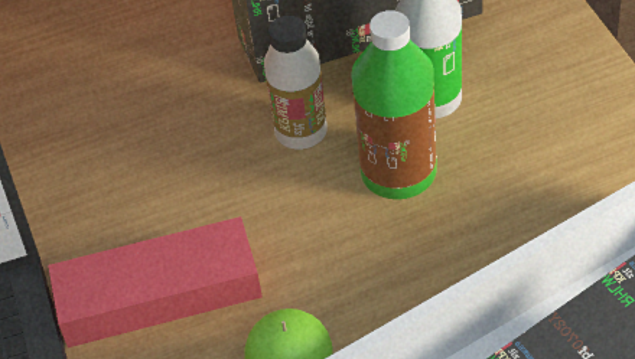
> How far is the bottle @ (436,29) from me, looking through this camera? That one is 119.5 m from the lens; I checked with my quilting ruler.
It looks closer to 119.5 cm, so I'd double-check that 119.5 m.
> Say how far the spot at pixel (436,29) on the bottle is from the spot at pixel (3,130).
40.2 cm
